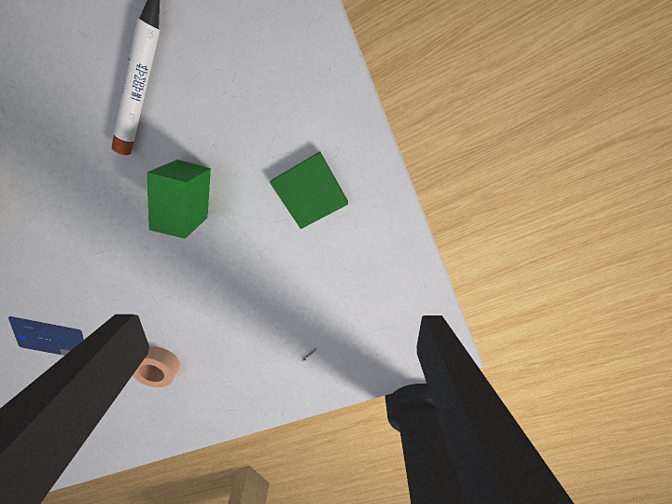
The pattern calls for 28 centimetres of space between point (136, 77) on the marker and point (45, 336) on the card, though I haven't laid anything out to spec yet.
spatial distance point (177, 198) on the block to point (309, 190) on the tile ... 10.7 centimetres.
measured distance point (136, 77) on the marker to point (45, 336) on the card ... 35.8 centimetres.
